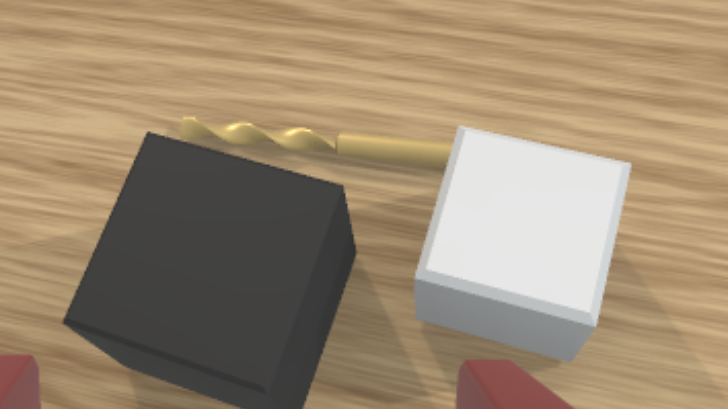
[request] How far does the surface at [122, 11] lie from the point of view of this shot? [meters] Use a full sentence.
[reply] The camera sees the surface at [122, 11] at a depth of 0.202 metres.
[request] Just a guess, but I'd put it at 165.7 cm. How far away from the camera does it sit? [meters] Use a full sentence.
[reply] The distance from the camera to the surface at [122, 11] is 0.202 metres.
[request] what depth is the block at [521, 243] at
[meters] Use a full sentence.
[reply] Measured from the camera, the block at [521, 243] is 0.146 metres away.
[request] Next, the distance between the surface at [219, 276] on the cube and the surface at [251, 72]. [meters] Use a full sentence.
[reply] As the crow flies, the surface at [219, 276] on the cube to the surface at [251, 72] is 0.067 metres.
